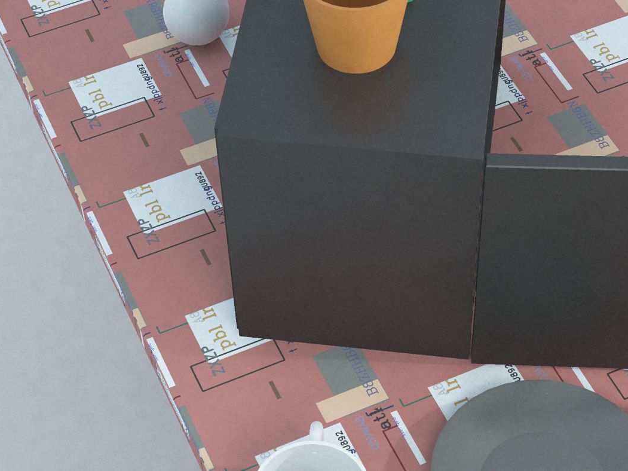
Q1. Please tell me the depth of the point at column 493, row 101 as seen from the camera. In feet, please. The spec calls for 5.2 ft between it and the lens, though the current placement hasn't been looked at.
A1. 5.3 ft

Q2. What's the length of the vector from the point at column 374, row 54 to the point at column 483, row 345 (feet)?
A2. 0.9 ft

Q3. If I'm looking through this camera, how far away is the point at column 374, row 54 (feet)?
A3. 4.2 ft

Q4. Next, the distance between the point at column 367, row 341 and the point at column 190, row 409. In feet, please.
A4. 0.5 ft

